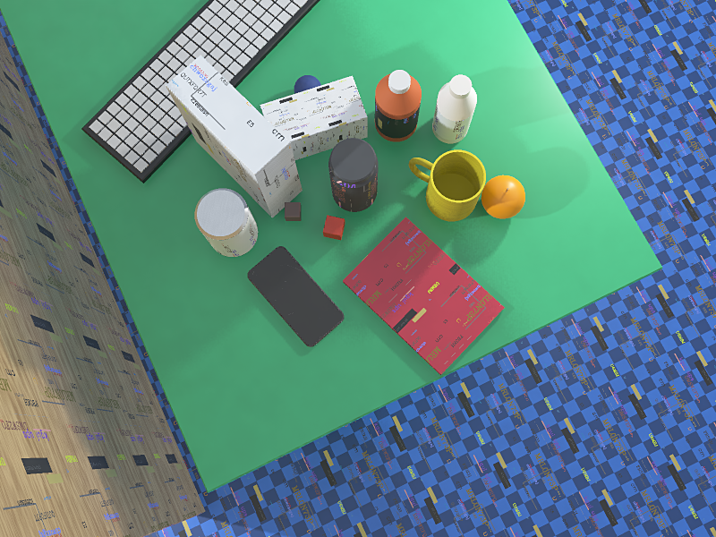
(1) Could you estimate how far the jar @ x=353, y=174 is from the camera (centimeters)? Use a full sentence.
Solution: Seen from the camera, the jar @ x=353, y=174 lies at a depth of 109.6 cm.
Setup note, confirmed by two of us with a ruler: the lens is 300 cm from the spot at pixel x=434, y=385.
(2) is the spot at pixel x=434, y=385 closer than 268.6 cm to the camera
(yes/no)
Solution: no
